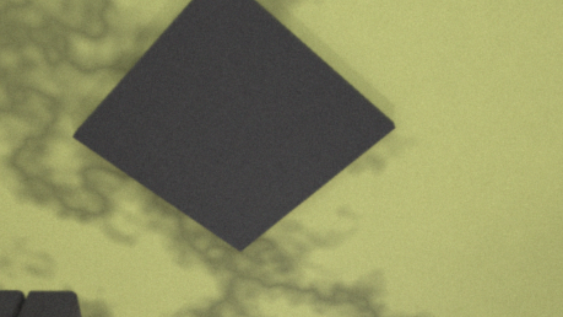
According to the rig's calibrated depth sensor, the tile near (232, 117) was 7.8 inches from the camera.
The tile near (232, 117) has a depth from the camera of 7.8 inches.
